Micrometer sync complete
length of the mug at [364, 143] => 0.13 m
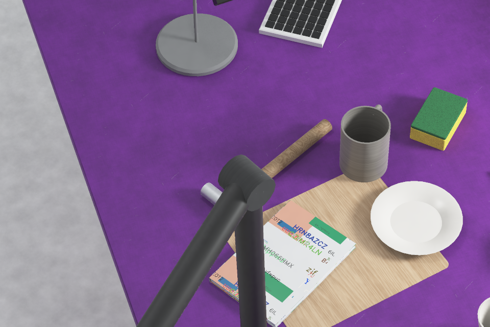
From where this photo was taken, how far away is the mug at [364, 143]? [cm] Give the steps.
Physical size ≈ 13.0 cm (from the question)
Opposite edges: (363, 182), (366, 106)
Size in the image = sqrt((366 - 363)^2 + (182 - 106)^2) = 76 px
Focal length ≈ 1490 px
Distance = focal length * physical size / size in the image = 1490 * 13.0 / 76 = 254.9 cm
